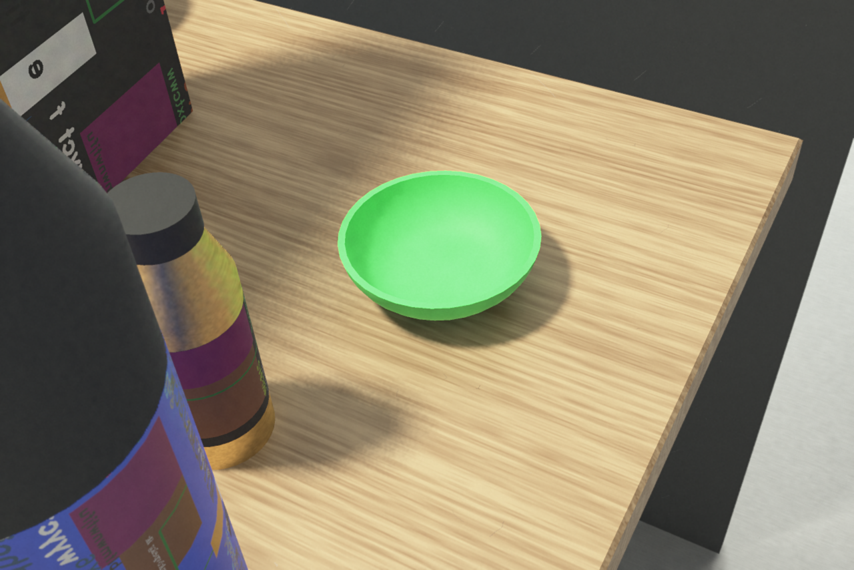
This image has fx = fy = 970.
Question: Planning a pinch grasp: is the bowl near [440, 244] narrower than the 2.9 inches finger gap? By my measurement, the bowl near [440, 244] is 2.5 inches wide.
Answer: yes

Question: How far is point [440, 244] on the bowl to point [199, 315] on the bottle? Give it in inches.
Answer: 4.5 inches

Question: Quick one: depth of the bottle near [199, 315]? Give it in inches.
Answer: 9.1 inches

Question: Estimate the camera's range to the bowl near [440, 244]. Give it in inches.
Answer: 12.9 inches

